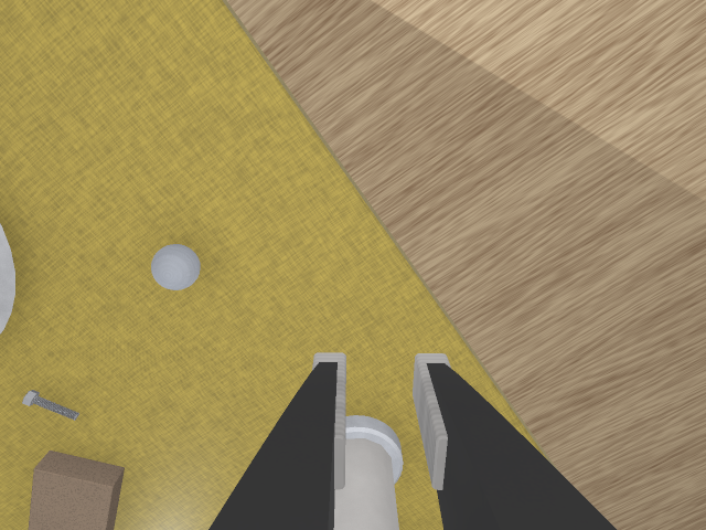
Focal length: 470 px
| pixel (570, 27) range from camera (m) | 0.911 |
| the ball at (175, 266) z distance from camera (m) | 0.366 |
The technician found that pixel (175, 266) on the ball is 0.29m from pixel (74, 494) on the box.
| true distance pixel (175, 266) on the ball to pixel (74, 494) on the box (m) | 0.29 |
